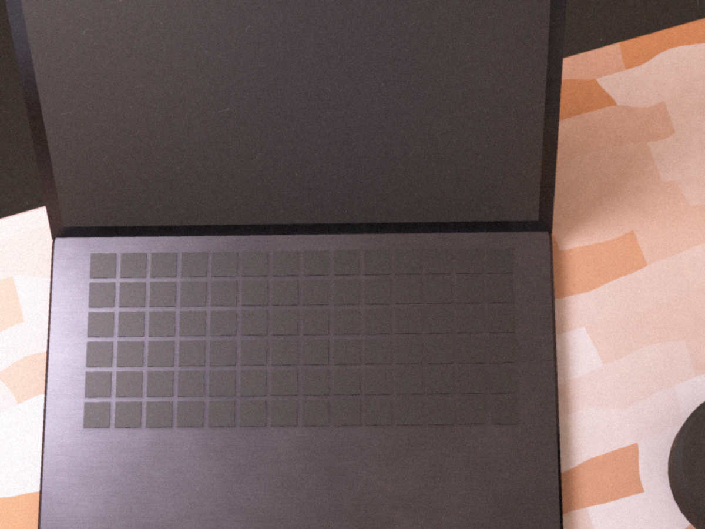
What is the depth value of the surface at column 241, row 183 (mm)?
1065 mm
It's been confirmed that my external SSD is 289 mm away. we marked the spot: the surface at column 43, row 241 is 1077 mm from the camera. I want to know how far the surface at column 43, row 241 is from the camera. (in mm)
1077 mm
